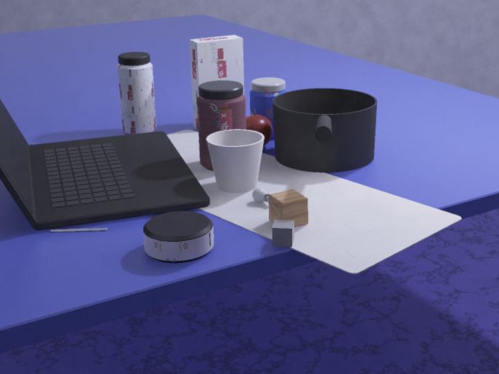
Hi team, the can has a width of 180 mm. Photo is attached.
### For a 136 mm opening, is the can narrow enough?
no

